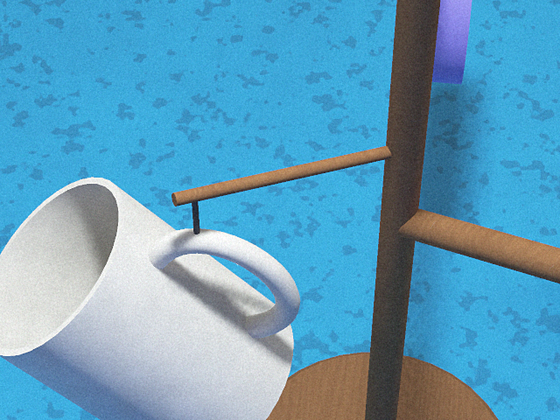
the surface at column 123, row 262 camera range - 65 centimetres
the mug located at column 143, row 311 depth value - 65 centimetres
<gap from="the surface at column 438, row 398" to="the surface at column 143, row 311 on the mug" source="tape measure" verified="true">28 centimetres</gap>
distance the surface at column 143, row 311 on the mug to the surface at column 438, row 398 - 28 centimetres
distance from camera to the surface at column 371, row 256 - 97 centimetres
